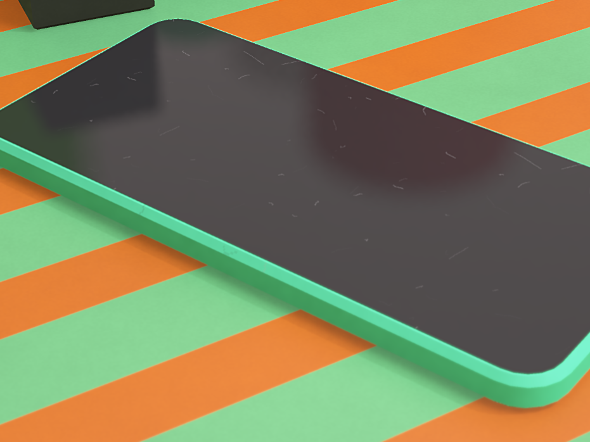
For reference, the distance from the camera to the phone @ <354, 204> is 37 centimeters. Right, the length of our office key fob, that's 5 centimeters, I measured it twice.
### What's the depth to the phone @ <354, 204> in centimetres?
37 centimeters

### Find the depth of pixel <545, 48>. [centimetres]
45.8 centimeters

